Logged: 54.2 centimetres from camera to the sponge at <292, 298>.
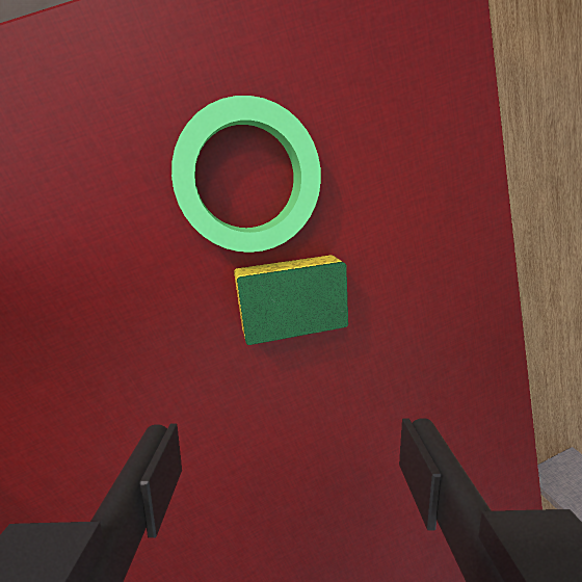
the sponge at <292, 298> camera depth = 54.2 centimetres
